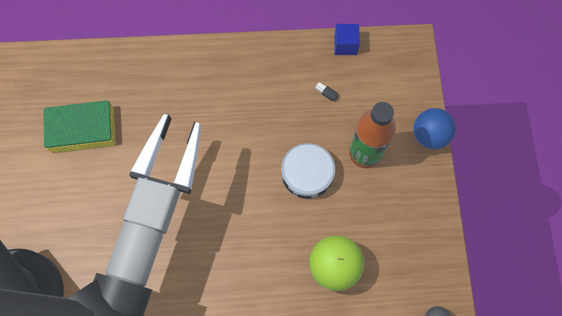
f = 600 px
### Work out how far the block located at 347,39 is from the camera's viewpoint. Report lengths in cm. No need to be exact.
Somewhere near 101 cm.

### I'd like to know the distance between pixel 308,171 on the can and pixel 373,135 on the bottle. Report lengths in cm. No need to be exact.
Approximately 13 cm.

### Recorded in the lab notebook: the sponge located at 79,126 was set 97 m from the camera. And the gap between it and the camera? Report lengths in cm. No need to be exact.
It looks closer to 97 cm, so I'd double-check that 97 m.

